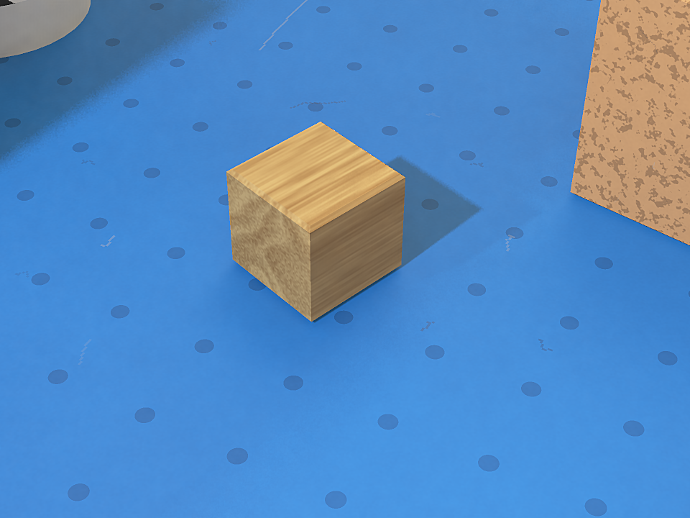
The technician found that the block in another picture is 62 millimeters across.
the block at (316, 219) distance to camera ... 245 millimeters
